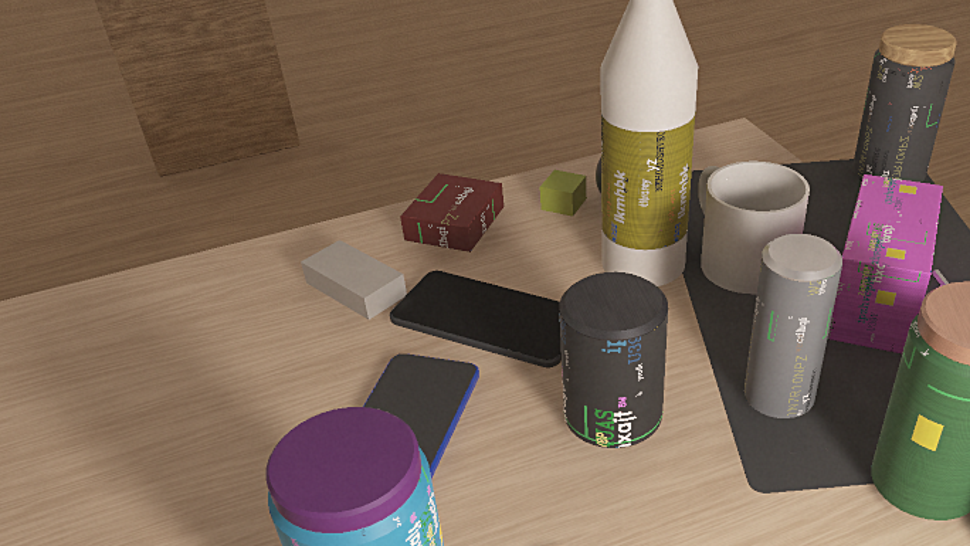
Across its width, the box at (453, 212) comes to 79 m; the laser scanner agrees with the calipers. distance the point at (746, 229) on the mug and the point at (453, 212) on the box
279 millimetres
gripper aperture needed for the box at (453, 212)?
Roughly 79 millimetres. The 79 m figure must have the wrong number or unit.
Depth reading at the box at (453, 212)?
869 millimetres
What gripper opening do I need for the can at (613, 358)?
70 millimetres
